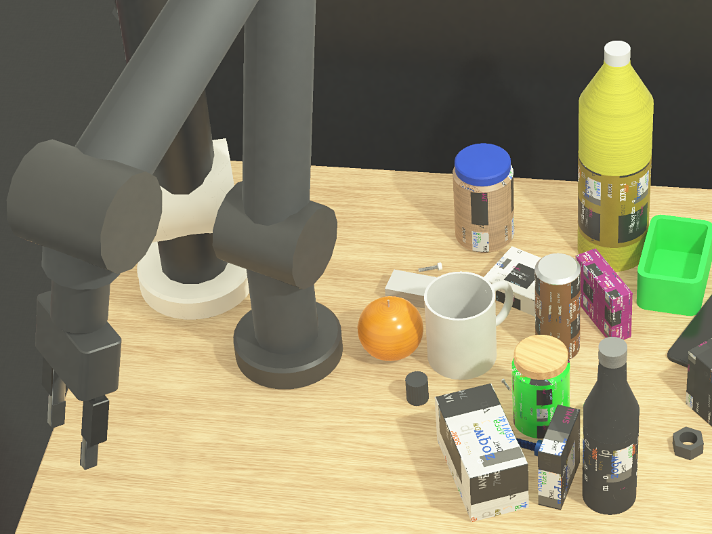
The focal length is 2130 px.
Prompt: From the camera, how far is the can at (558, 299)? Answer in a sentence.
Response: The can at (558, 299) is at a depth of 245 cm.

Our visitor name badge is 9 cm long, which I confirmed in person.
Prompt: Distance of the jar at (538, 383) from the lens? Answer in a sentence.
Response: Relative to the camera, the jar at (538, 383) sits at a depth of 237 cm.

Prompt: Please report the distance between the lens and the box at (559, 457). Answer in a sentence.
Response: The depth of the box at (559, 457) is 229 cm.

